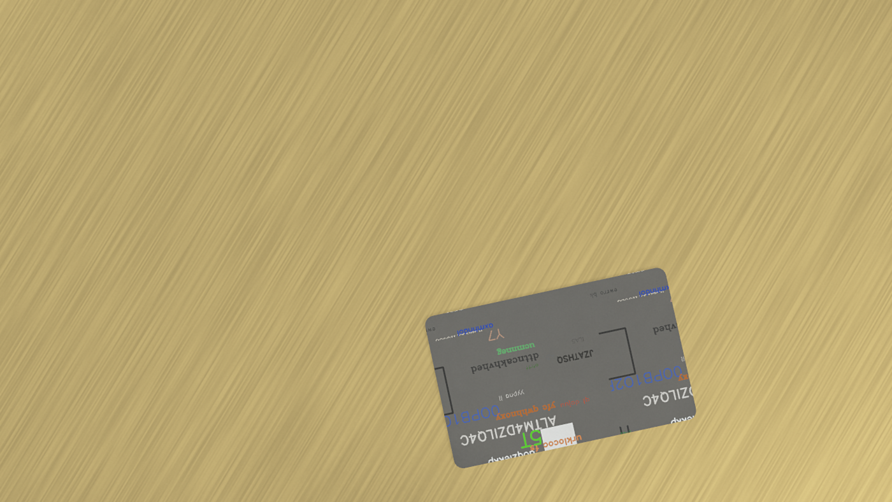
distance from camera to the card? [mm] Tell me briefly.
Somewhere near 668 mm.

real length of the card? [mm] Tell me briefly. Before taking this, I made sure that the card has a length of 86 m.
About 86 mm, going by the photo. Is 86 m a typo?

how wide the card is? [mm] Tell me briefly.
It measures about 54 mm.

